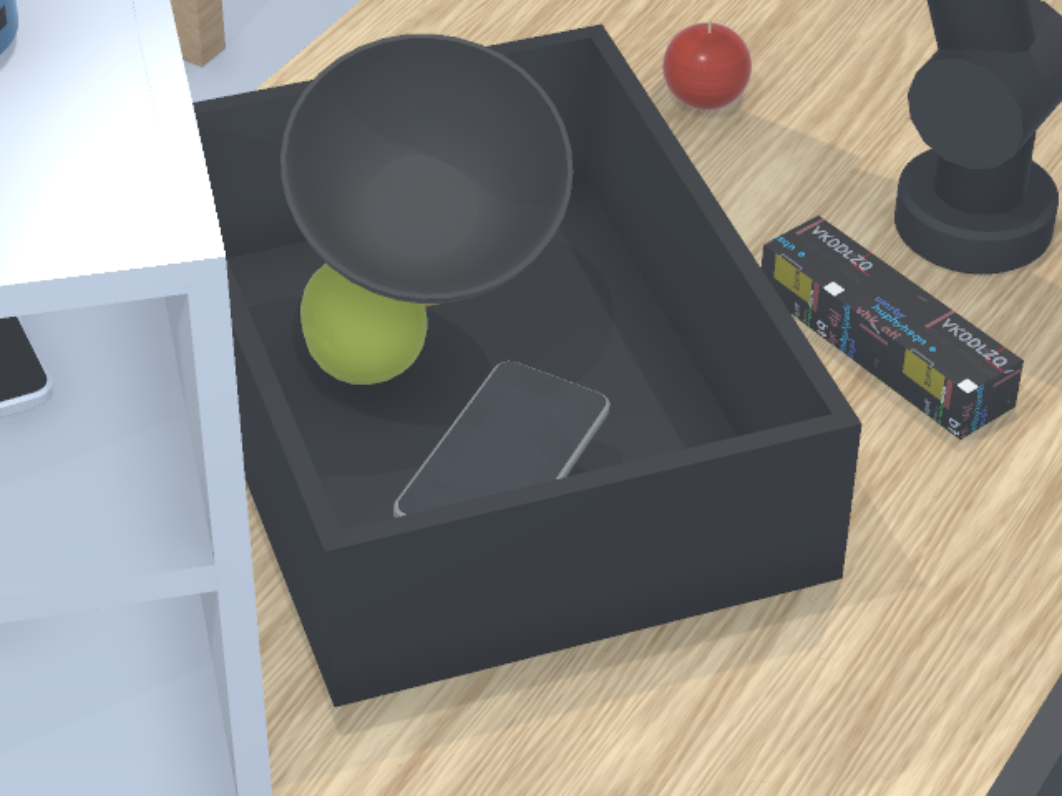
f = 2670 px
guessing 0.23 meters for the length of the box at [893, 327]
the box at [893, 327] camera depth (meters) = 1.62
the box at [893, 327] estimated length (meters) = 0.18
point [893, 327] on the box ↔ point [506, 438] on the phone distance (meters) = 0.26
